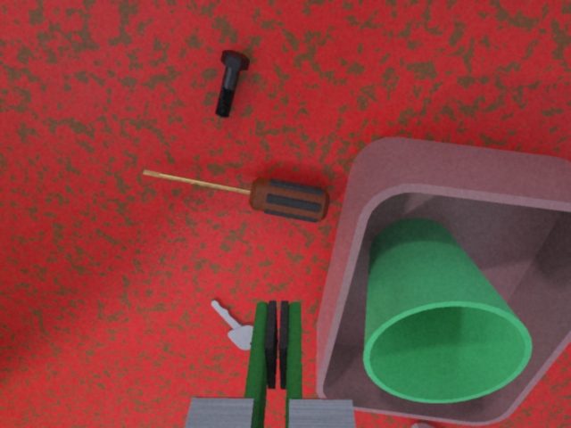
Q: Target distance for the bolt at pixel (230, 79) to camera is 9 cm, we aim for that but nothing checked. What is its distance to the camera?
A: It's roughly 19.2 cm from the lens.
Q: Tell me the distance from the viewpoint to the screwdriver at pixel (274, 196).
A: Estimated at 21.6 cm.
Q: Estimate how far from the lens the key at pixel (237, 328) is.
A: That's 30.7 cm.
